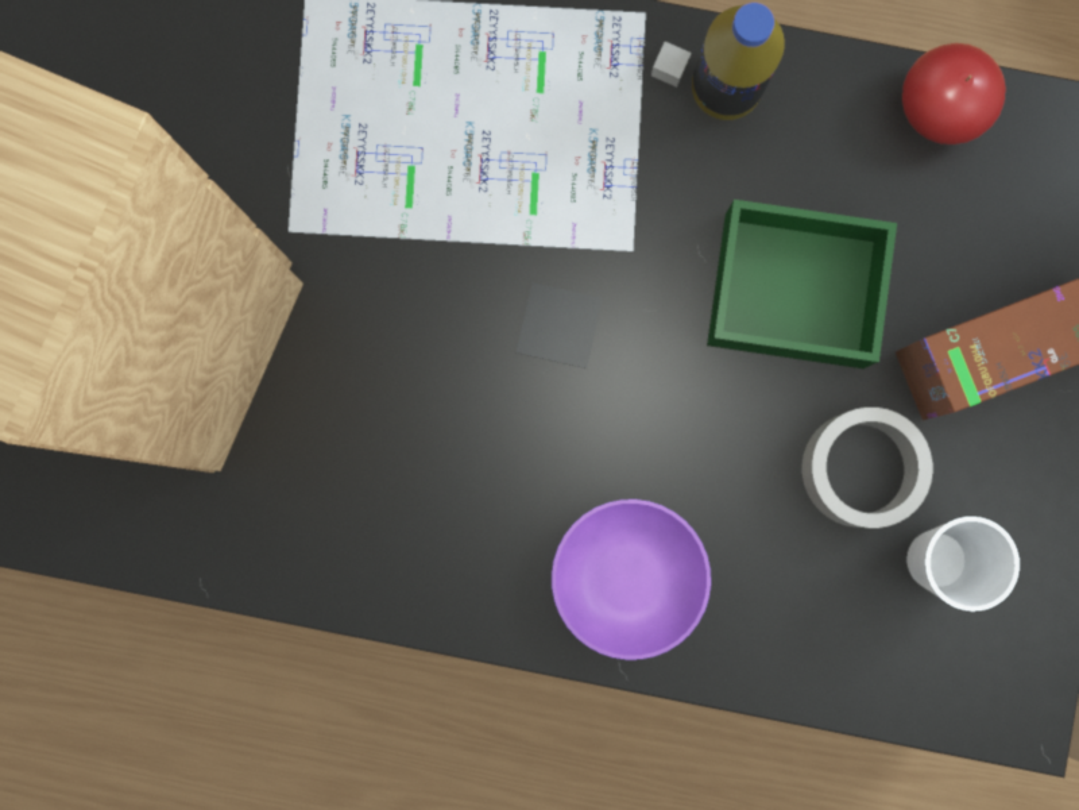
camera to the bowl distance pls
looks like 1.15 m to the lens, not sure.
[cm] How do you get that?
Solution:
Actual size ≈ 13.1 cm
Endpoints: (552, 579), (710, 579)
Size in pixels = 710 − 552 = 158 px
Focal length ≈ 1460 px
Depth = focal length × actual size ÷ size in pixels = 1460 × 13.1 ÷ 158 = 121.1 cm
